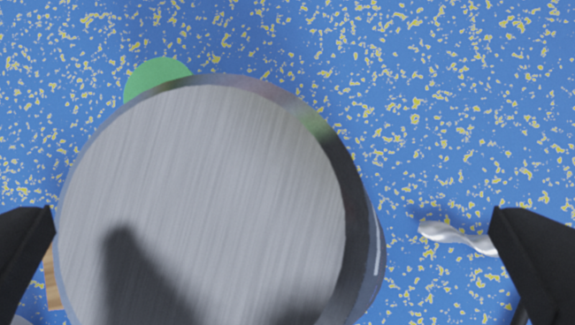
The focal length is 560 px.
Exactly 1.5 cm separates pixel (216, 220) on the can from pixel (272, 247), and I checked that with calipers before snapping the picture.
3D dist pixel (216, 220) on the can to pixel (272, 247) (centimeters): 1.5
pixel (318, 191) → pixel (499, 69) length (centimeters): 18.4
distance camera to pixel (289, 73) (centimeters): 29.7
